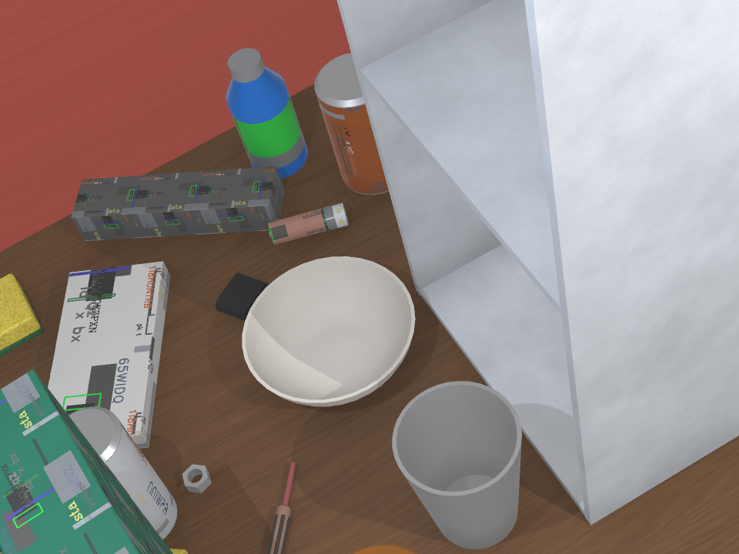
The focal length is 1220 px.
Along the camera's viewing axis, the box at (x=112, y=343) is 104.6 centimeters out.
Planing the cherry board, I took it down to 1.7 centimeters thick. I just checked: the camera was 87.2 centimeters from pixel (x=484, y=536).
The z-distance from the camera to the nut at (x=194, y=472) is 97.3 centimeters.
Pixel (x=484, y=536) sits 87.2 centimeters from the camera.
